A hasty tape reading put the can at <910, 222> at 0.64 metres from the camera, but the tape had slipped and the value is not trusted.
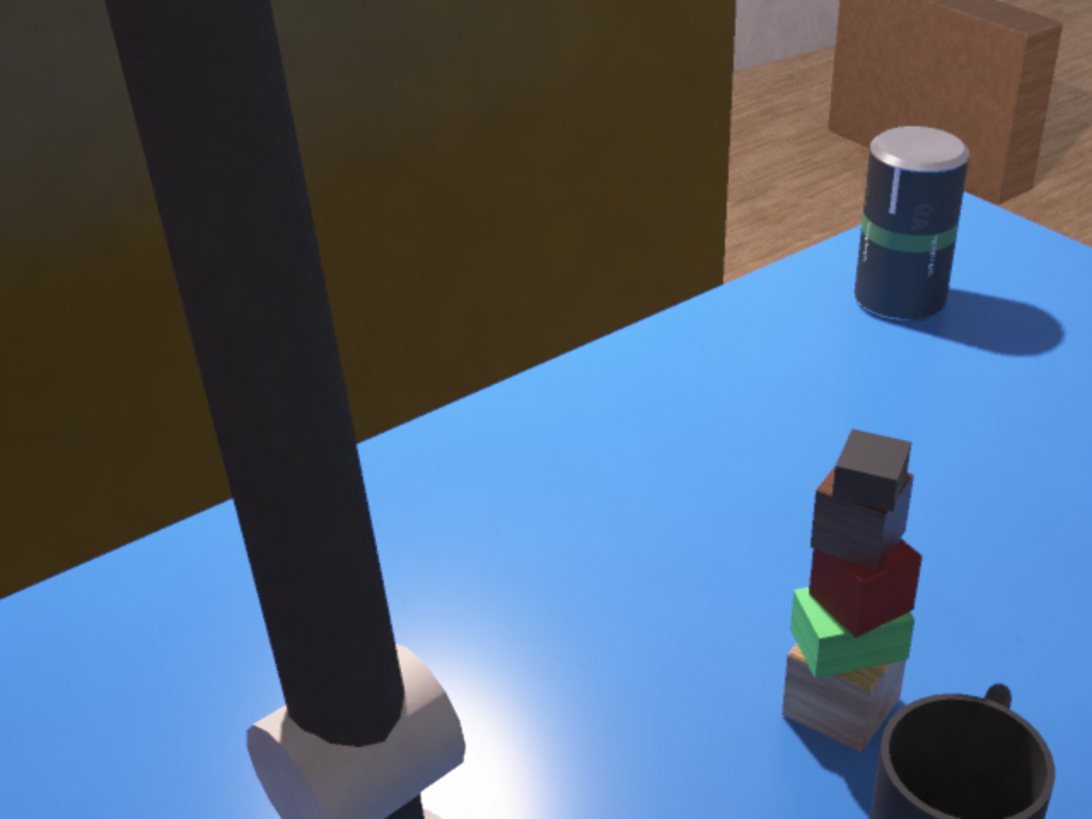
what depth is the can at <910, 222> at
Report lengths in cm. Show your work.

Actual size ~ 6.3 cm
Opposite edges: (862, 216), (955, 231)
Size in pixels = sqrt((955 - 862)**2 + (231 - 216)**2) = 94 px
Focal length ~ 1390 px
Depth = focal length * actual size / size in pixels = 1390 * 6.3 / 94 = 93.2 cm
